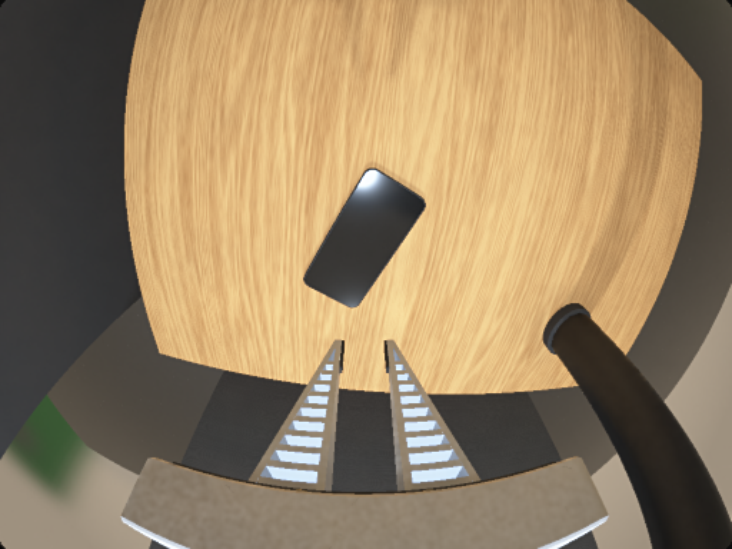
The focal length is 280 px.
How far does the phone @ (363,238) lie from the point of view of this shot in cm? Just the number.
29.9
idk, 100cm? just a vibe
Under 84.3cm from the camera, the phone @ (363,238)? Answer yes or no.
yes
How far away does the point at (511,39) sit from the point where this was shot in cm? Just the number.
20.4
